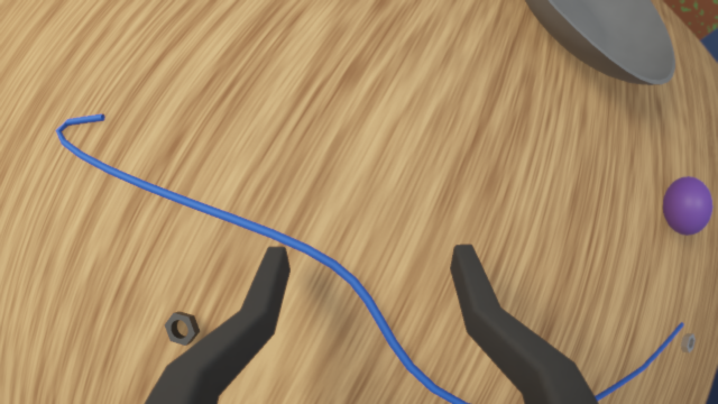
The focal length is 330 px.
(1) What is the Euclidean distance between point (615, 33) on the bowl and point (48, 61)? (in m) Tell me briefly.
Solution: Straight-line distance, point (615, 33) on the bowl to point (48, 61): 0.42 metres.
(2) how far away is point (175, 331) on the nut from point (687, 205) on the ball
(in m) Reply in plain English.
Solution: Straight-line distance, point (687, 205) on the ball to point (175, 331) on the nut: 0.289 metres.
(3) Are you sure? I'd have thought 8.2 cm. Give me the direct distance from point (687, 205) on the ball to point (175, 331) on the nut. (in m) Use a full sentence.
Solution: The segment joining point (687, 205) on the ball and point (175, 331) on the nut has a length of 0.289 metres.
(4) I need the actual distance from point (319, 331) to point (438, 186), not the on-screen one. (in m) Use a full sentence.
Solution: Measured in 3D, the distance from point (319, 331) to point (438, 186) is 0.083 metres.
